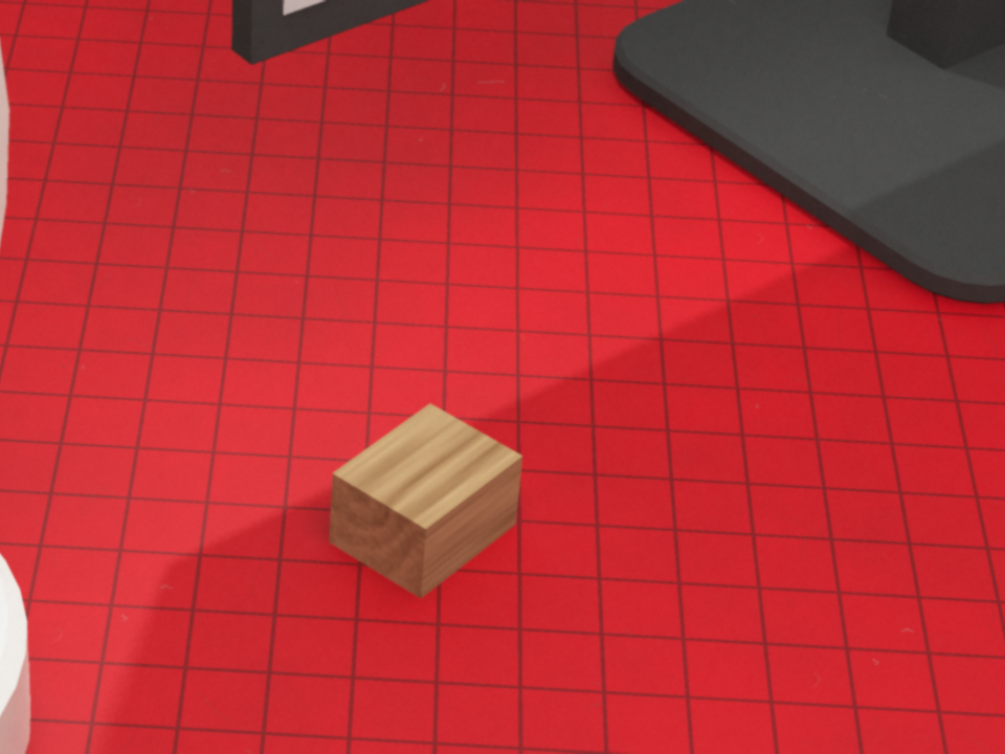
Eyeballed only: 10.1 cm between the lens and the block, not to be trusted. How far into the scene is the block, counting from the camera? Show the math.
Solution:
True span ~ 4.6 cm
Edges: (351, 556), (497, 441)
Apparent span = sqrt((497 - 351)**2 + (556 - 441)**2) = 186 px
Focal length ~ 2720 px
Depth = focal length * true span / apparent span = 2720 * 4.6 / 186 = 67.3 cm
